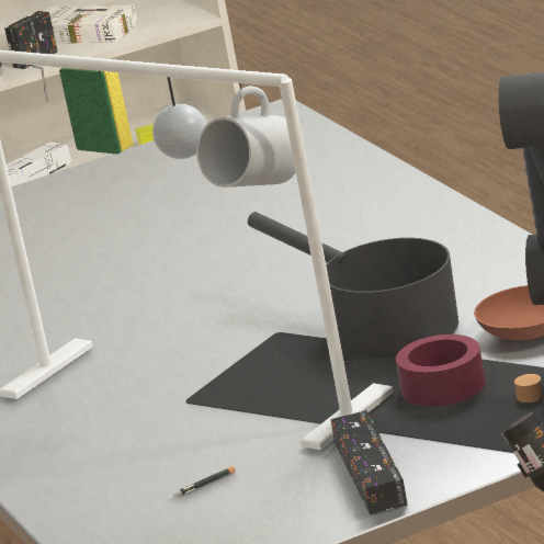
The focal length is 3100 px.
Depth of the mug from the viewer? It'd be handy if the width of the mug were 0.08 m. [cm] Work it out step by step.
True size ≈ 11.2 cm
Opposite edges: (196, 147), (288, 130)
Apparent size = √((288 - 196)² + (147 - 130)²) = 94 px
Depth = focal length × true size / apparent size = 3100 × 11.2 / 94 = 369.4 cm
